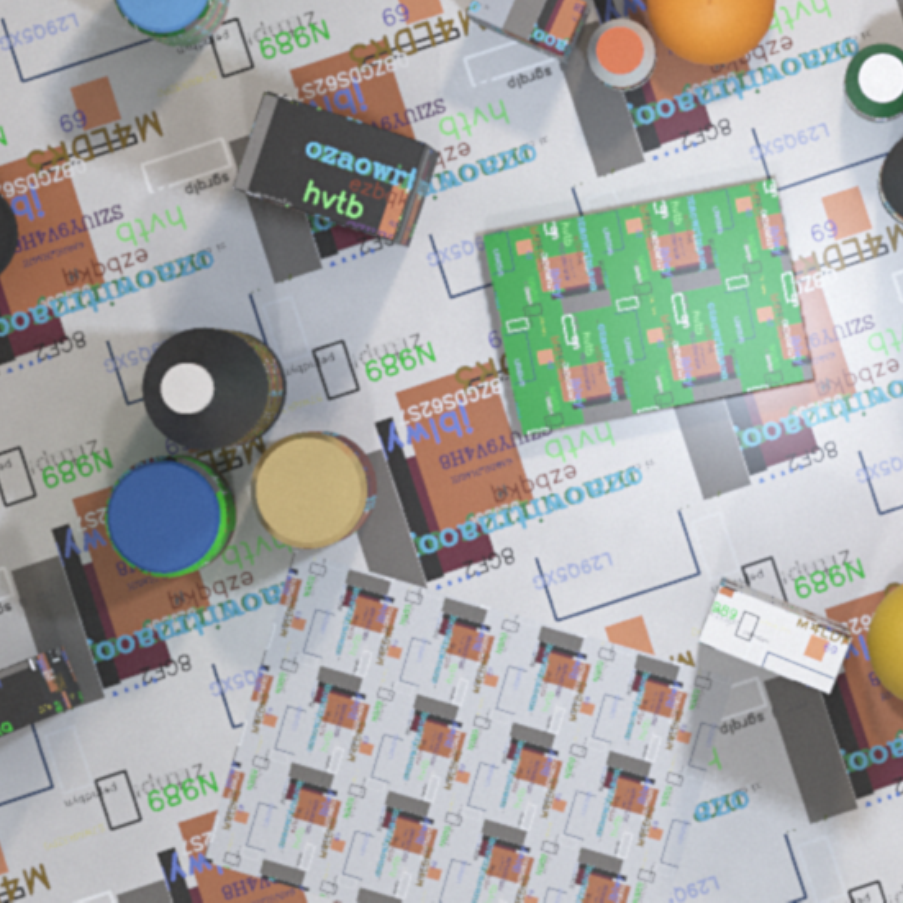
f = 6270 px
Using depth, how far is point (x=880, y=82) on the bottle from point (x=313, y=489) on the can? 0.44 m
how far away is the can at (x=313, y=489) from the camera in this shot 3.97 m
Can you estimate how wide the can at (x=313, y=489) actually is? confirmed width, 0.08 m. 0.08 m
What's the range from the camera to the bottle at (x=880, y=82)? 4.04 m
